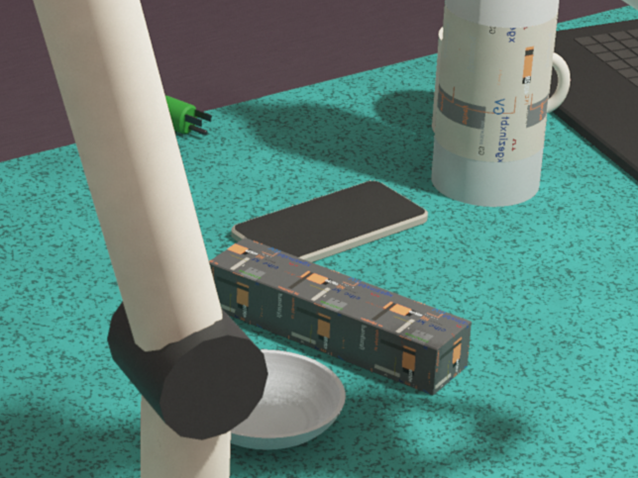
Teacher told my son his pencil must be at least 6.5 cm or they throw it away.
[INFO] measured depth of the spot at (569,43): 193 cm
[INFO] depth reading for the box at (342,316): 144 cm
